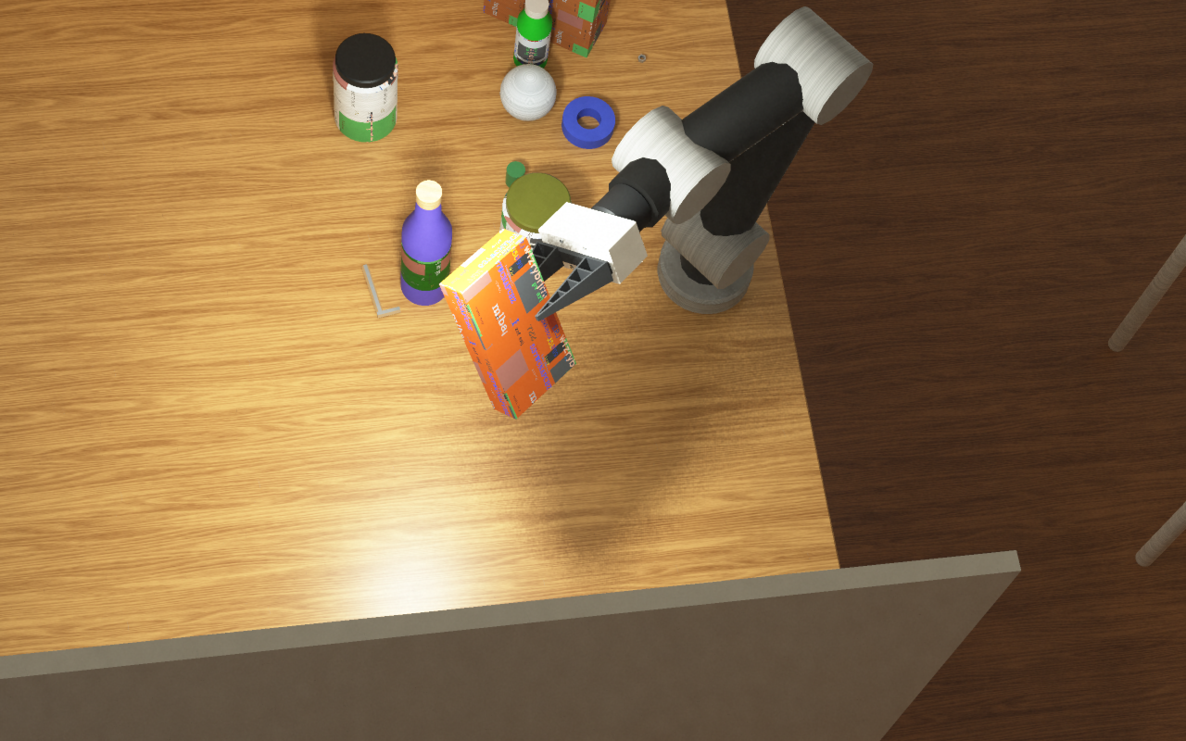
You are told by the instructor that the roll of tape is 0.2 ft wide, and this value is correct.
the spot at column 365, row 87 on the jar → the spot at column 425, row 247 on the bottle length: 0.7 ft
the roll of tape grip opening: 0.2 ft
